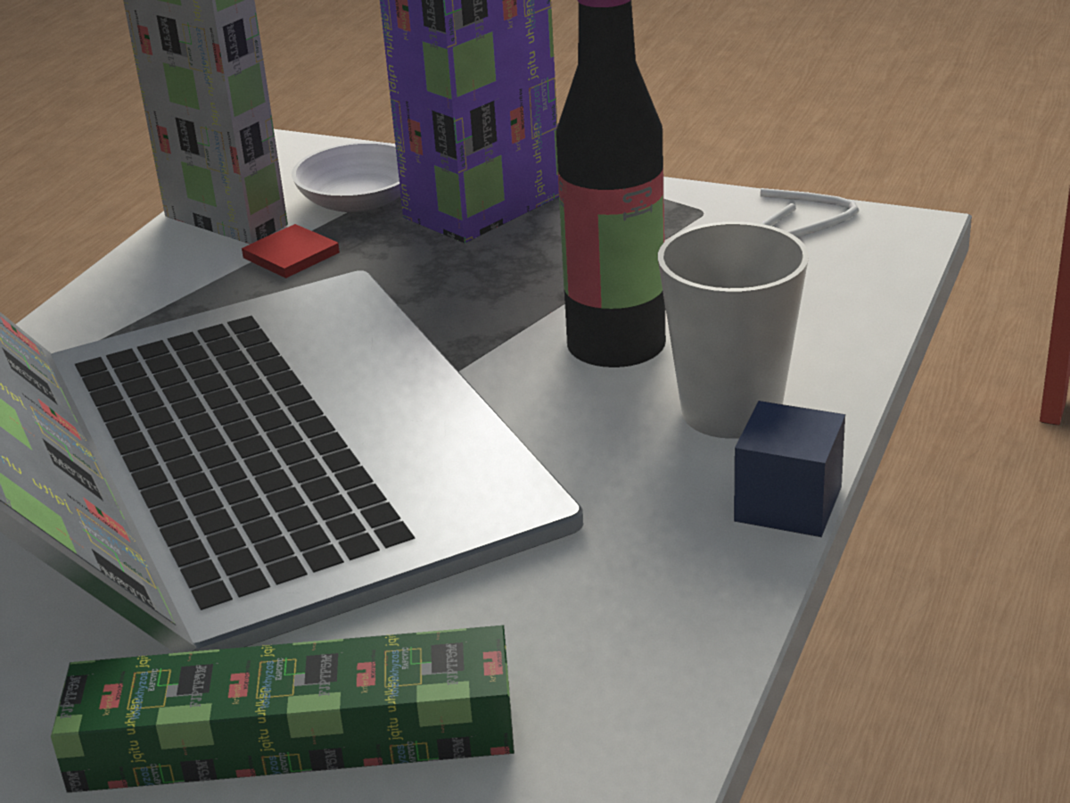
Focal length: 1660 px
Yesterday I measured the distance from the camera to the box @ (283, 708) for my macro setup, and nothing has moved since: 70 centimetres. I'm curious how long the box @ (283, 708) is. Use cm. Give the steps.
Distance = 70.0 cm (from the question)
Opposite edges: (53, 728), (508, 689)
Size in the image = √((508 - 53)² + (728 - 689)²) = 457 px
Actual size = distance × size in the image / focal length = 70.0 × 457 / 1660 = 19.3 cm
